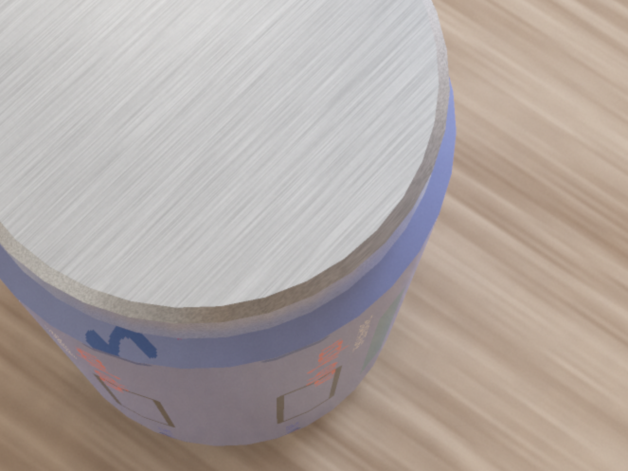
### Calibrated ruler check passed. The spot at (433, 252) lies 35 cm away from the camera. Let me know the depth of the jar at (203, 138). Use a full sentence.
Along the camera's viewing axis, the jar at (203, 138) is 20.5 cm out.

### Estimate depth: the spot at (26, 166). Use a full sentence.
The depth of the spot at (26, 166) is 20.3 cm.

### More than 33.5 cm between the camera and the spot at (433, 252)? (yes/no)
yes

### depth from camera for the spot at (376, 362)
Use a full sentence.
Measured from the camera, the spot at (376, 362) is 34.1 cm away.

